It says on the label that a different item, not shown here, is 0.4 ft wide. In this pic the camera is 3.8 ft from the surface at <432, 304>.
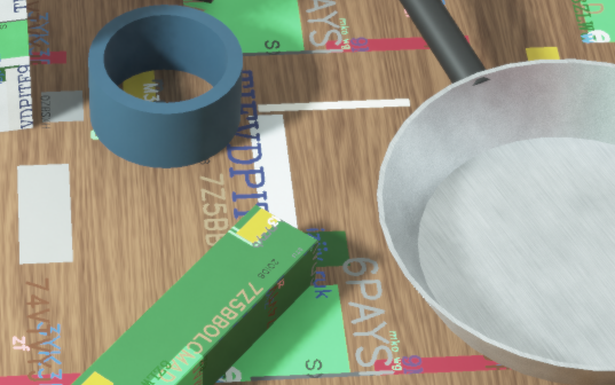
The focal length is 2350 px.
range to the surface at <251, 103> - 4.3 ft
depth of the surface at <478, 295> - 4 ft
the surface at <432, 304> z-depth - 3.8 ft
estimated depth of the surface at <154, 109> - 4 ft
